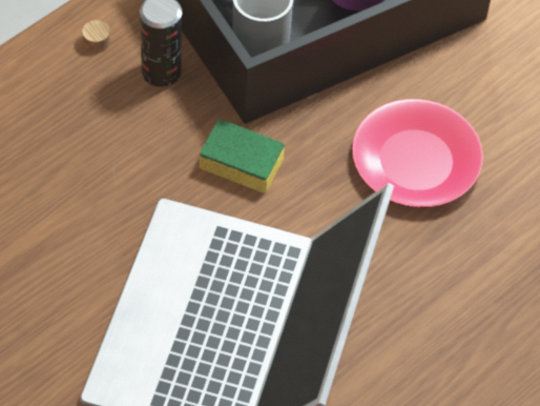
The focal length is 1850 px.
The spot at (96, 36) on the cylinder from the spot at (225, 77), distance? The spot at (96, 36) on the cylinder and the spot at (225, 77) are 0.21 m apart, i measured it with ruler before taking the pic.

0.21 m

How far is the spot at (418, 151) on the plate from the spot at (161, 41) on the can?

0.4 m

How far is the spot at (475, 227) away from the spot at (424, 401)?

0.29 m

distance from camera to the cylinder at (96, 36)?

2.74 m

